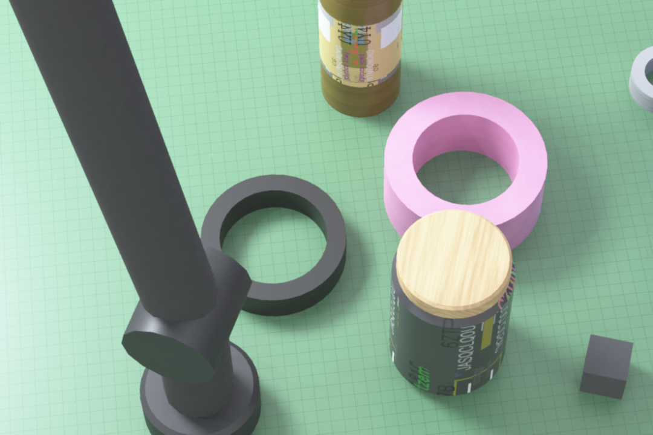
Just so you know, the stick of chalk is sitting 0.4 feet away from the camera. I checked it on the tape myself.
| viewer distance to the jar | 4 feet |
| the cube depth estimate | 4.3 feet |
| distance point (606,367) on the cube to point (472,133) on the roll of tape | 0.7 feet |
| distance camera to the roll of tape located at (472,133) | 4.6 feet |
